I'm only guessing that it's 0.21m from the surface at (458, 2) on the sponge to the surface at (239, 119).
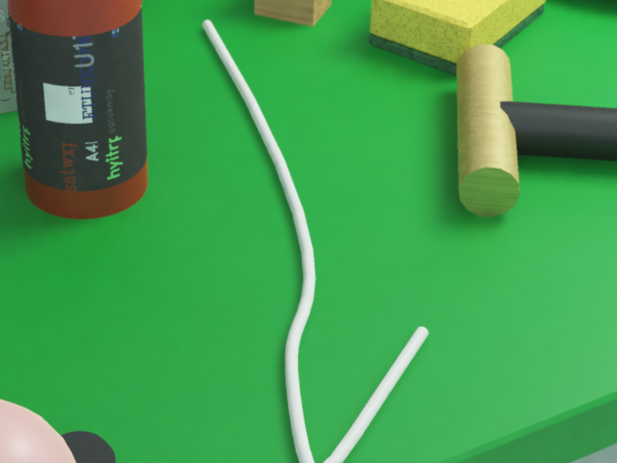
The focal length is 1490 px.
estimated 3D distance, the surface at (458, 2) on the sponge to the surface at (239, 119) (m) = 0.132
